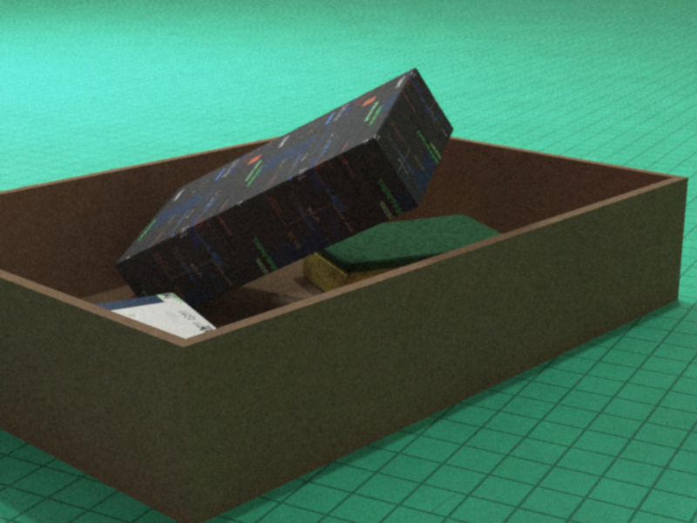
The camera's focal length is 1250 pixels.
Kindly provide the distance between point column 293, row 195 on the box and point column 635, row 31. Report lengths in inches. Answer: about 61.5 inches
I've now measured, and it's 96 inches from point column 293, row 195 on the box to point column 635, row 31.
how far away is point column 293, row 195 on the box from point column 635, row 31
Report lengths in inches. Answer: 96 inches
